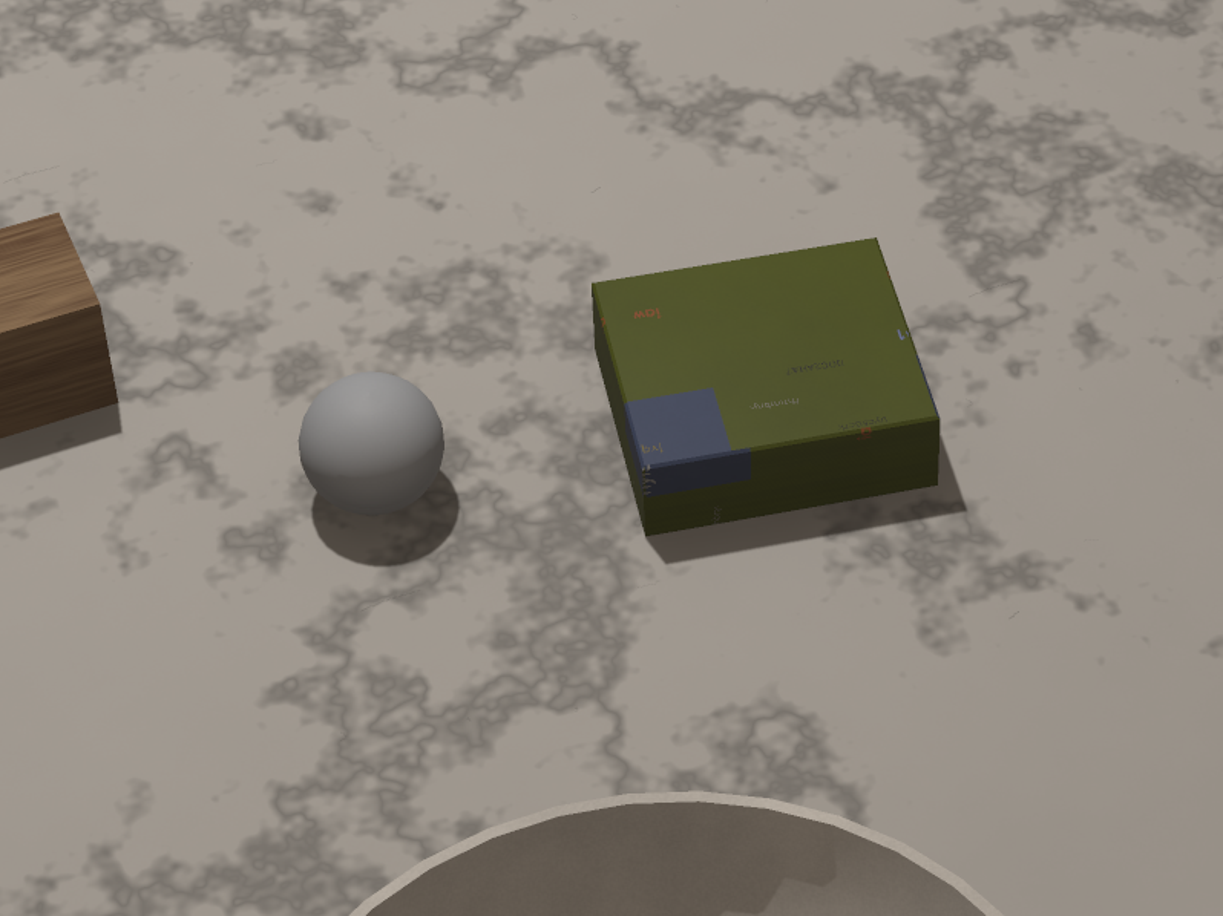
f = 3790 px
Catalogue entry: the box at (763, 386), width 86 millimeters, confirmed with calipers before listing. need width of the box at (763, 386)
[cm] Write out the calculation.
Physical size ~ 8.6 cm (given)
So the width is 8.6 cm.
